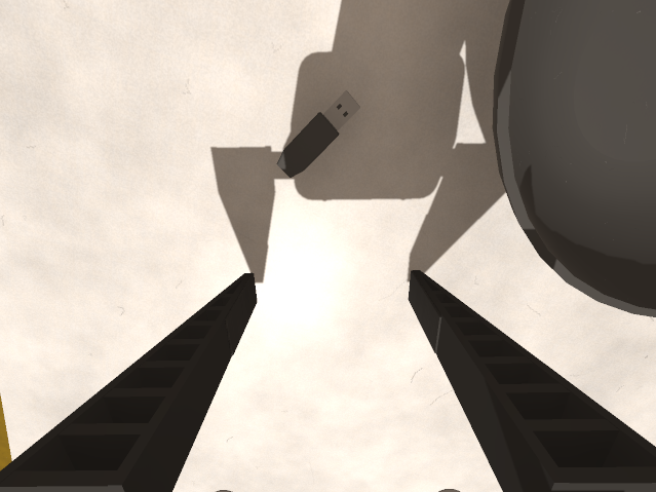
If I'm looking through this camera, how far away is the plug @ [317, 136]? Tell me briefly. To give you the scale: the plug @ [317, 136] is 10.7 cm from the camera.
It's 10.7 cm away.
